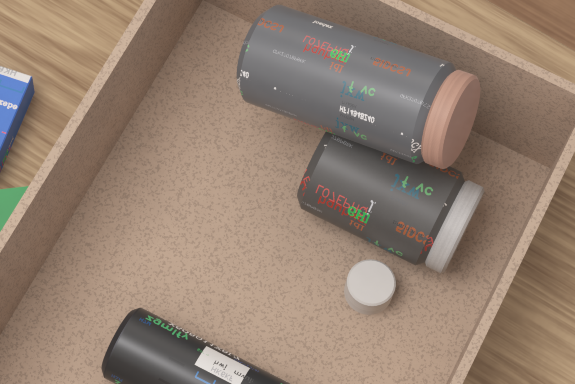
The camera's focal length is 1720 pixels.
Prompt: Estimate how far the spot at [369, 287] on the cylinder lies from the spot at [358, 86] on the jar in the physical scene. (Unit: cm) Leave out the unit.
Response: 15

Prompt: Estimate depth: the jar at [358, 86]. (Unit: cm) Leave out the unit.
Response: 111.9

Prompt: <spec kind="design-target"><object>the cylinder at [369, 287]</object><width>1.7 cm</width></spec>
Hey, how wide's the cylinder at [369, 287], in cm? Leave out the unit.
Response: 3.3

